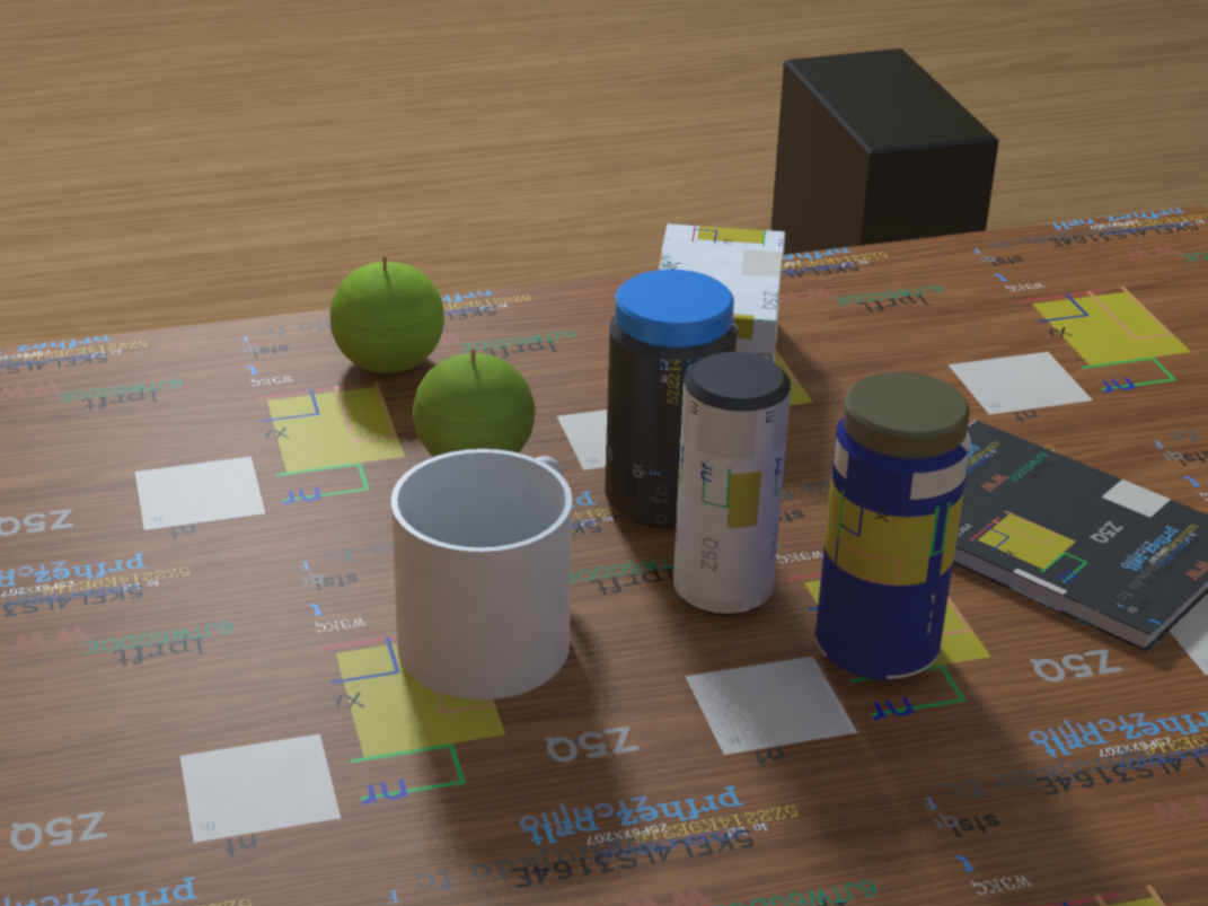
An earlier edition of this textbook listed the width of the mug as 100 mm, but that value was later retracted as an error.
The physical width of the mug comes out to 86 mm.
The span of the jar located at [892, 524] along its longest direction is 156 mm.
